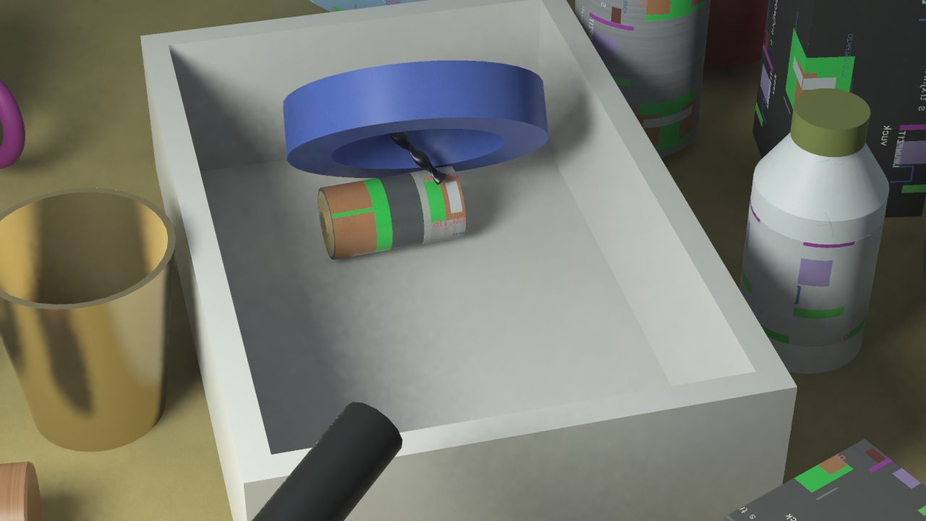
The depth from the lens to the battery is 82 cm.
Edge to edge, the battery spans 3 cm.
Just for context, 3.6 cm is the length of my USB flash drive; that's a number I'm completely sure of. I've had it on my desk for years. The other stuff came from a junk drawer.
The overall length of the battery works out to 6 cm.
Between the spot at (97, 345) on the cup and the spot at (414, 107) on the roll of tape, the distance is 16 cm.
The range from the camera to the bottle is 74 cm.
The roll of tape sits 75 cm from the camera.
